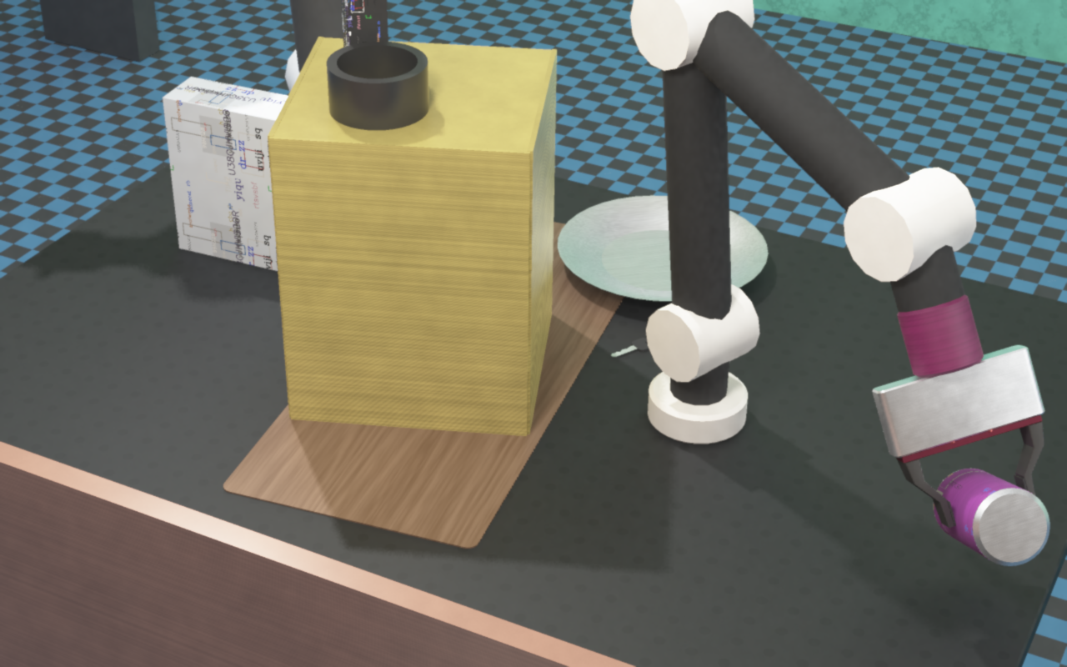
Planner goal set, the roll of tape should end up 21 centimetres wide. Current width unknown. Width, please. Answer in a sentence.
The width across the roll of tape works out to 9 centimetres.

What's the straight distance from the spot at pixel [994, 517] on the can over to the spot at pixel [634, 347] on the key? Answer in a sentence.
The straight-line distance between the spot at pixel [994, 517] on the can and the spot at pixel [634, 347] on the key is 54 centimetres.

